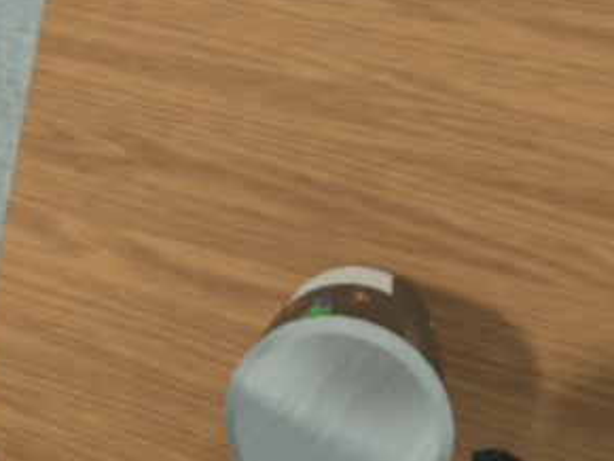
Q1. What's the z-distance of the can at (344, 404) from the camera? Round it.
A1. Approx. 8 inches.

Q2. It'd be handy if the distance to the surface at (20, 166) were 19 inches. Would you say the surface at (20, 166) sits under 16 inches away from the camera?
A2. Yes.

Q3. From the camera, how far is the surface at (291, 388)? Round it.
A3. Approx. 8 inches.

